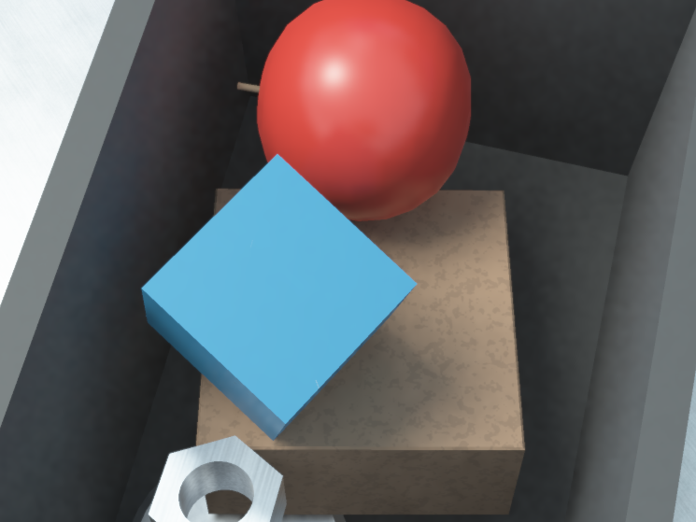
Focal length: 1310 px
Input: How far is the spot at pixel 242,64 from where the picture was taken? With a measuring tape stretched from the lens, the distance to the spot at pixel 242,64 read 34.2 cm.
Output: 34.2 cm
